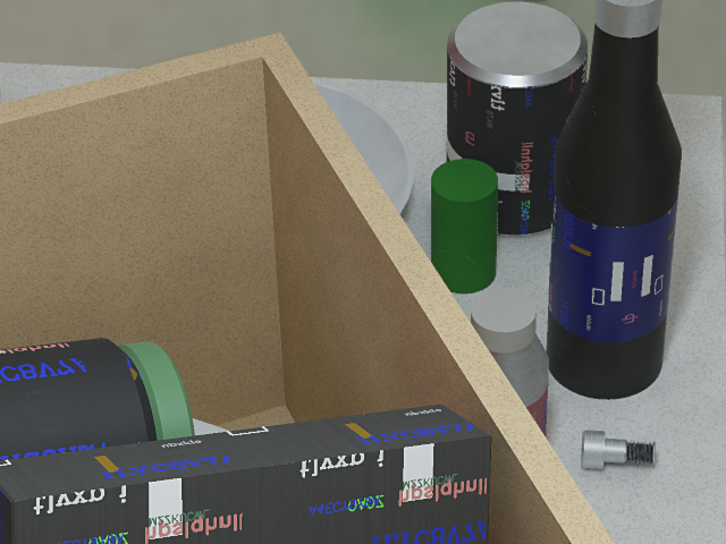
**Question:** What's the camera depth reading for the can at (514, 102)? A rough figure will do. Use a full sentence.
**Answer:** Seen from the camera, the can at (514, 102) lies at a depth of 116 centimetres.

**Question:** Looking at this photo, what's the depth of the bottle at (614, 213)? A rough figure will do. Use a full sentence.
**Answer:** Measured from the camera, the bottle at (614, 213) is 105 centimetres away.

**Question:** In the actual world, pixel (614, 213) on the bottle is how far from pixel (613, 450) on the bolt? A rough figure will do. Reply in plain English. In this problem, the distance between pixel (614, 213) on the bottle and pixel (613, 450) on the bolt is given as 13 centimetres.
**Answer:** Straight-line distance, pixel (614, 213) on the bottle to pixel (613, 450) on the bolt: 13 centimetres.

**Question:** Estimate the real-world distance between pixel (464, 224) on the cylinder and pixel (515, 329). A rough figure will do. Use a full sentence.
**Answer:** The vector from pixel (464, 224) on the cylinder to pixel (515, 329) has a length of 17 centimetres.

